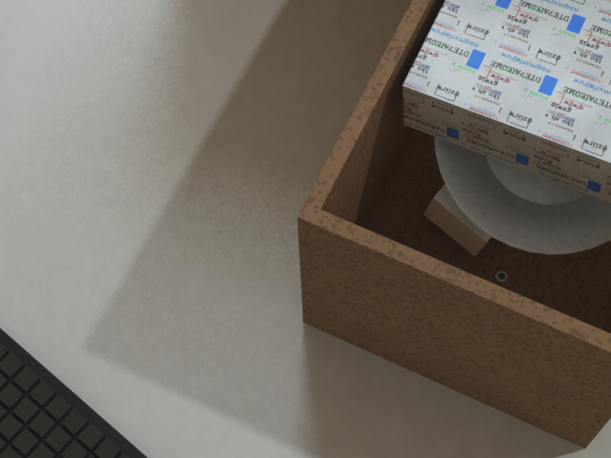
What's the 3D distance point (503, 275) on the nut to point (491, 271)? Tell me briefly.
Looks like 0.5in.
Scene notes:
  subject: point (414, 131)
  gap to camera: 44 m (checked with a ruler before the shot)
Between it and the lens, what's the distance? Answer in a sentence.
Roughly 43.7in. The 44 m figure must have the wrong number or unit.
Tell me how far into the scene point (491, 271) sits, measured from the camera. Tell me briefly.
Maybe 41.4in.
